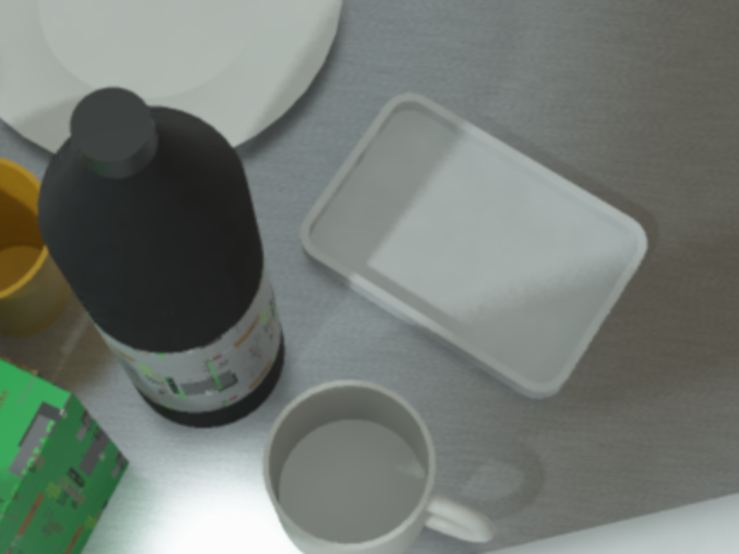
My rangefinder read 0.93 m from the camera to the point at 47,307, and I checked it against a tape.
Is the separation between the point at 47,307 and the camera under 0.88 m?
No.
